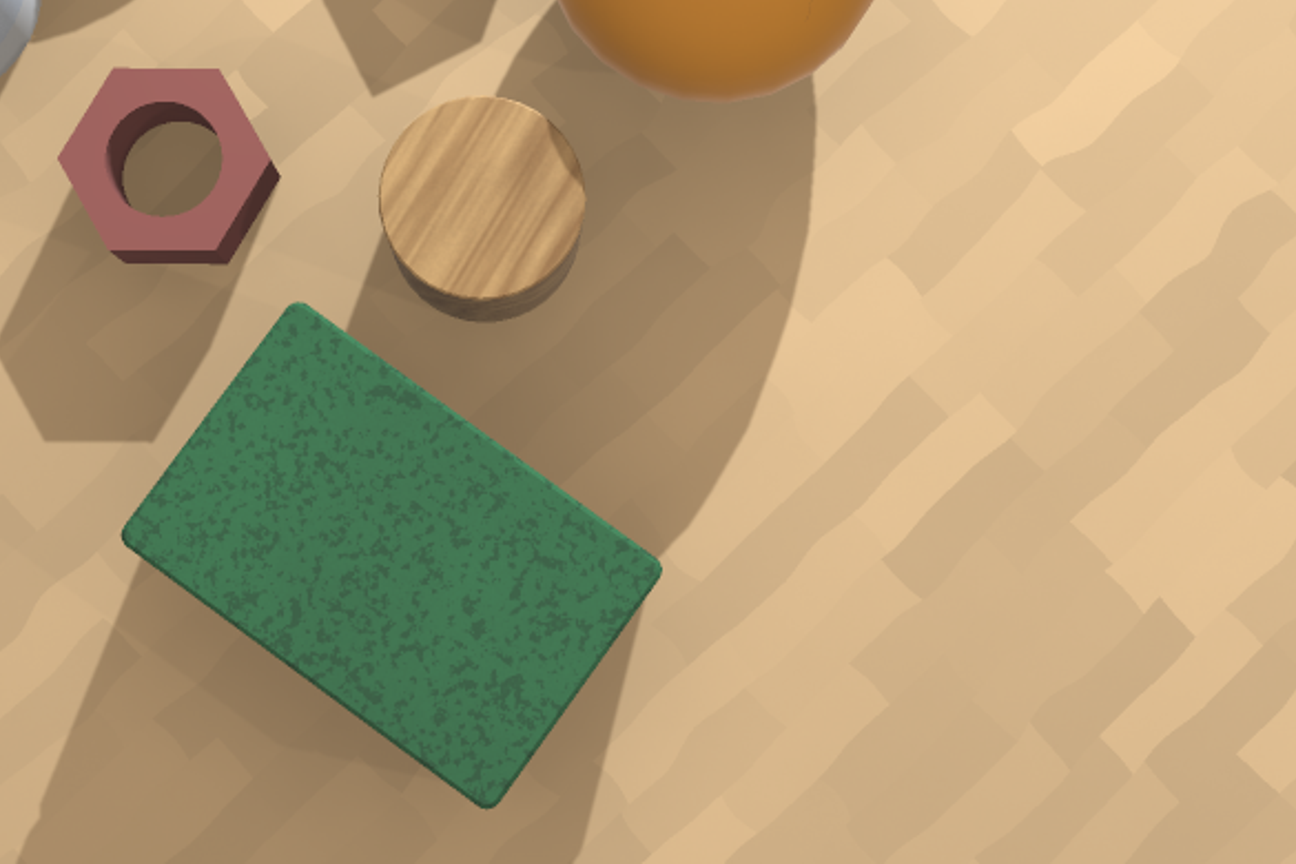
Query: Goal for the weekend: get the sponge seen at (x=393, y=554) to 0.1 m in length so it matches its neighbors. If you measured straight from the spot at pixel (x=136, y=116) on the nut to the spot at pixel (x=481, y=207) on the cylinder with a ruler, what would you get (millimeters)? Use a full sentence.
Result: Between the spot at pixel (x=136, y=116) on the nut and the spot at pixel (x=481, y=207) on the cylinder, the distance is 81 millimeters.
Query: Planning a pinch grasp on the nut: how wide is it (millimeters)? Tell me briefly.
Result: The true width of the nut is 38 millimeters.
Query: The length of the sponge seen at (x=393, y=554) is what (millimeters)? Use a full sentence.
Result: The true length of the sponge seen at (x=393, y=554), not its pixel size, is 91 millimeters.
